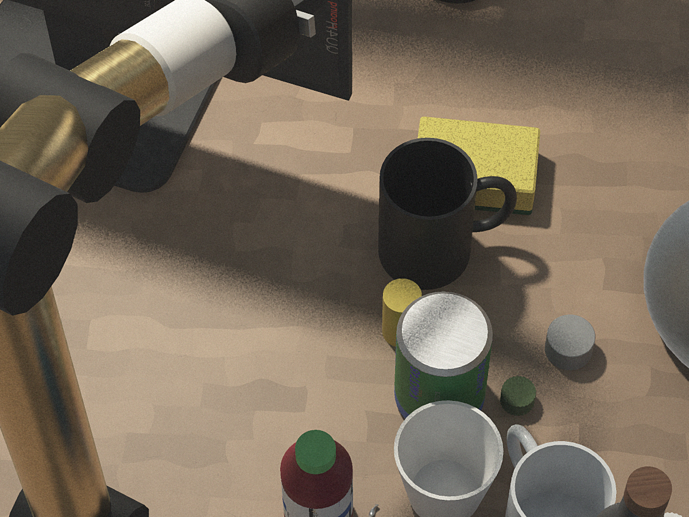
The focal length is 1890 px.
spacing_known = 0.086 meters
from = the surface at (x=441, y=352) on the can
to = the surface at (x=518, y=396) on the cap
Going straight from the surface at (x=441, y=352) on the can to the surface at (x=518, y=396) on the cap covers 0.086 meters.
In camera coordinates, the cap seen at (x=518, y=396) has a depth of 1.147 meters.
